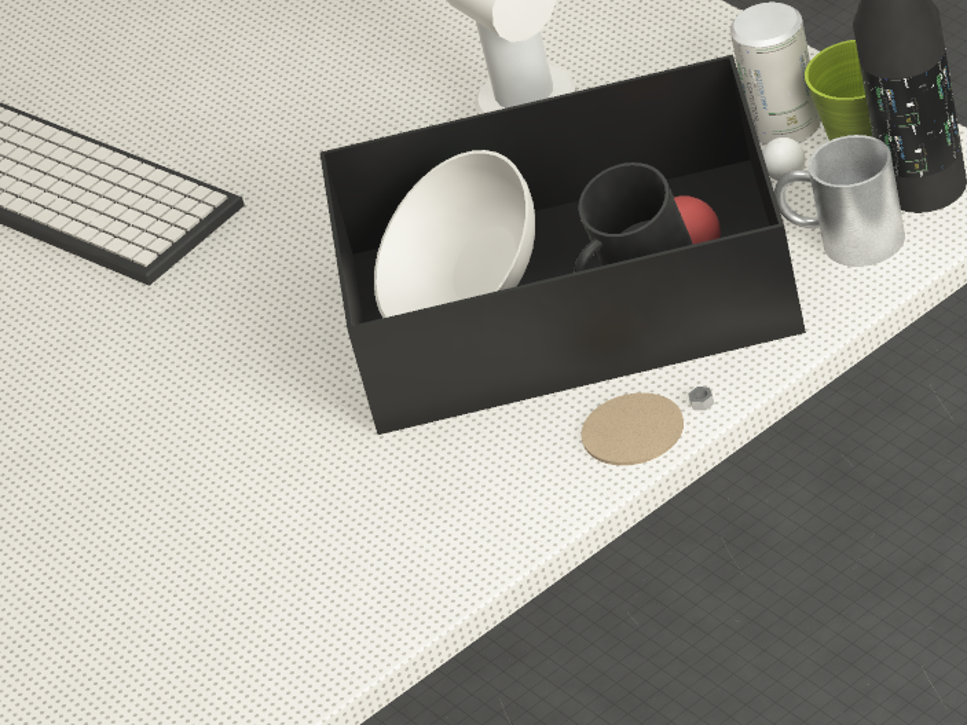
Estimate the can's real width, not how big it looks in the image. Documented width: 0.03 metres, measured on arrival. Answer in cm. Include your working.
Real size = 3.0 cm (from the question)
Answer: 3.0 cm
